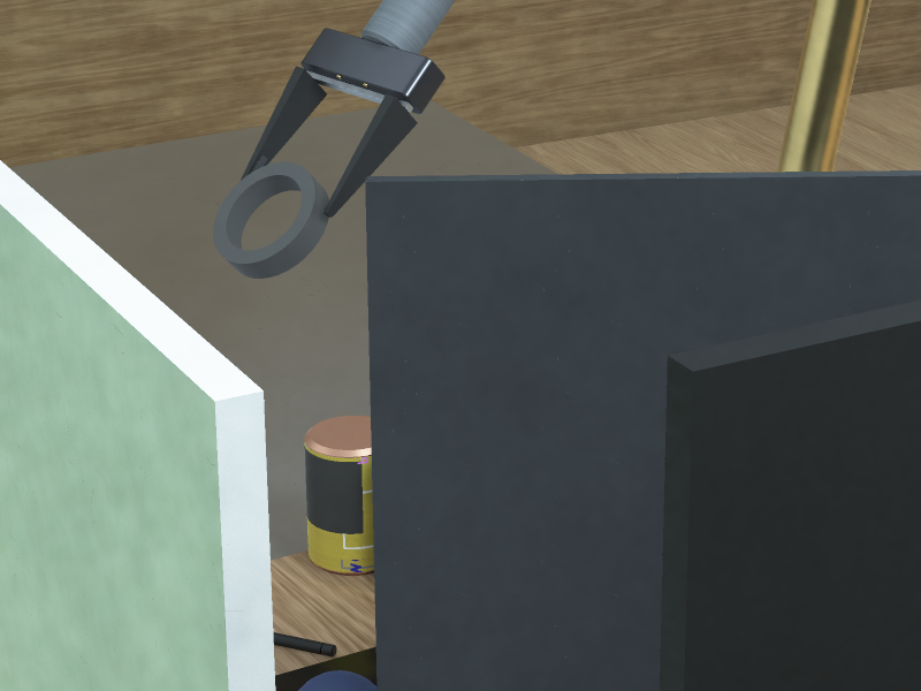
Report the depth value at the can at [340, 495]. 6.8 ft
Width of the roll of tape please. 0.3 ft
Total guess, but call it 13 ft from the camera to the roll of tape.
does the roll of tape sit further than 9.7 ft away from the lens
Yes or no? No
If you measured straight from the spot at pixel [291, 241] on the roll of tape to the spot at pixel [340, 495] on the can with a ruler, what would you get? 0.8 ft
